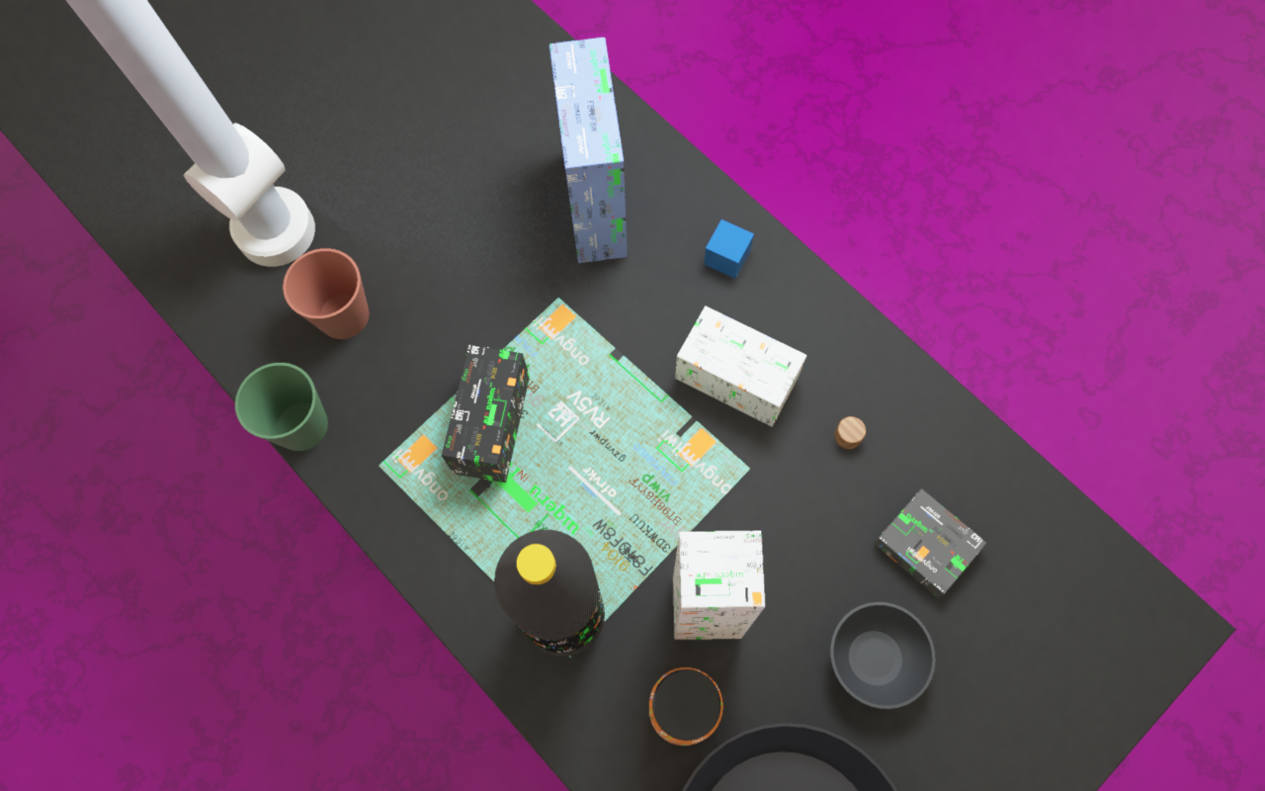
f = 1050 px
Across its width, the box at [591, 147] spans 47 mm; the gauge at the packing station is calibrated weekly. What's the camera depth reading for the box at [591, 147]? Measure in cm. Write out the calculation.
Physical size ≈ 4.7 cm (as stated)
Endpoints: (563, 153), (621, 146)
Size in the image = sqrt((621 - 563)^2 + (153 - 146)^2) = 58 px
Depth = focal length * physical size / size in the image = 1050 * 4.7 / 58 = 85.1 cm
